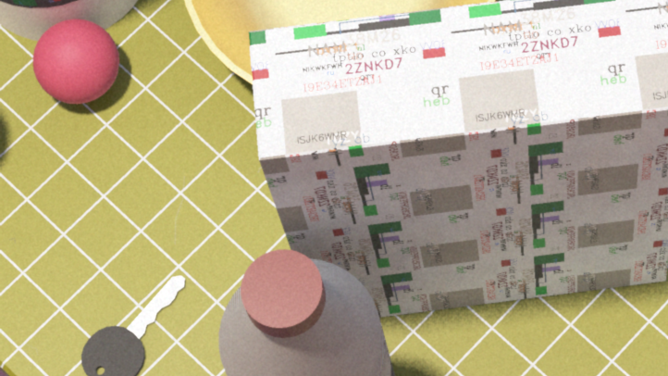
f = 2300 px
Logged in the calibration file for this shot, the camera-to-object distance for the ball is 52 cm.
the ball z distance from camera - 52 cm
